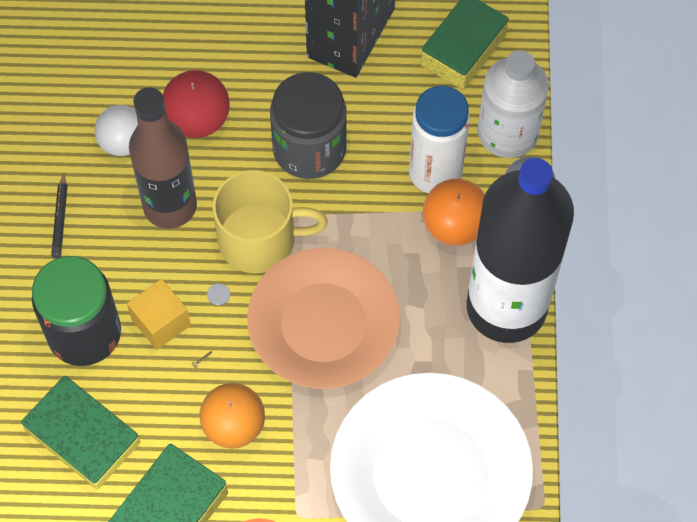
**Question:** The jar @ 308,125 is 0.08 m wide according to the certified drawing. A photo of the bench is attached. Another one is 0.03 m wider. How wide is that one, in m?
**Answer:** 0.11 m

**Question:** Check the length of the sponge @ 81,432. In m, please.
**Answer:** Approximately 0.11 m

